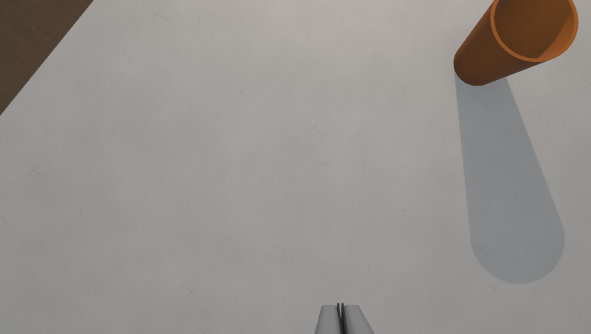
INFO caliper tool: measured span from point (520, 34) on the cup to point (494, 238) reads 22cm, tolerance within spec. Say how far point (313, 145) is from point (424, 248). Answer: It comes to 16.9cm.
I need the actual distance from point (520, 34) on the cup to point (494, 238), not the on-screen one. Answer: 22cm
